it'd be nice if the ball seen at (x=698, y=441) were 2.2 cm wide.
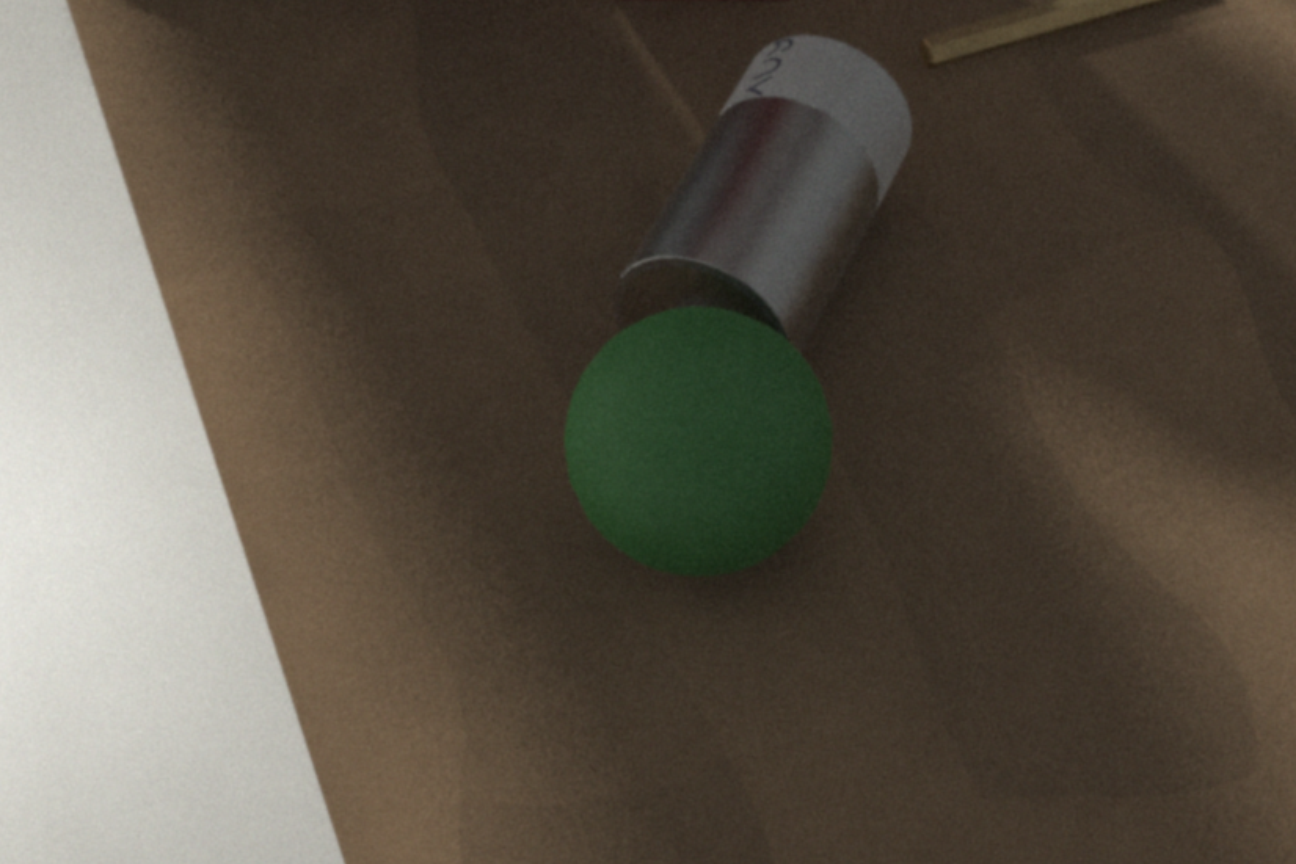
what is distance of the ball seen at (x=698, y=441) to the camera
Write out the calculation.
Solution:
Actual size ≈ 4.1 cm
Opposite edges: (565, 442), (830, 442)
Size in the image = 830 - 565 = 265 px
Focal length ≈ 2140 px
Depth = focal length × actual size / size in the image = 2140 × 4.1 / 265 = 33.1 cm
